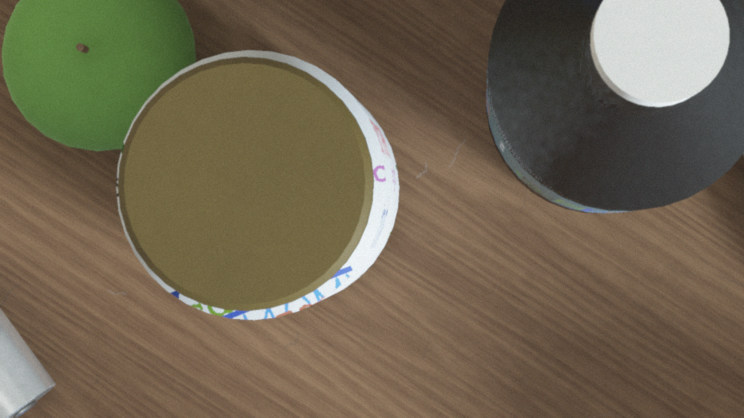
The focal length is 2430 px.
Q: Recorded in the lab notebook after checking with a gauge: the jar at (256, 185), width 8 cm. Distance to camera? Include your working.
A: Actual span ~ 8.0 cm (as stated)
Edge pixels: (156, 90), (349, 283)
Apparent span = sqrt((349 - 156)**2 + (283 - 90)**2) = 273 px
Depth = focal length * actual span / apparent span = 2430 * 8.0 / 273 = 71.2 cm
